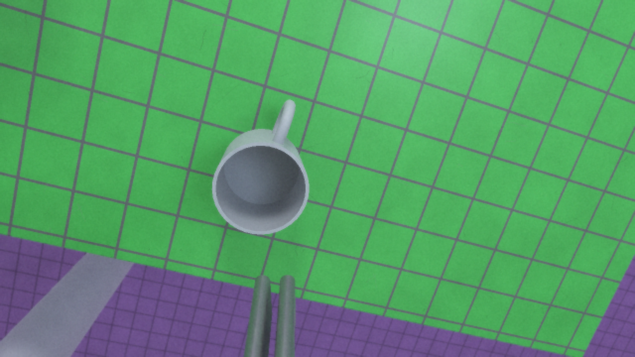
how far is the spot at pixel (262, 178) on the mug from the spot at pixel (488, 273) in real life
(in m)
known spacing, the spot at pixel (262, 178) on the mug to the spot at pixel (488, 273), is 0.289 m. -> 0.289 m
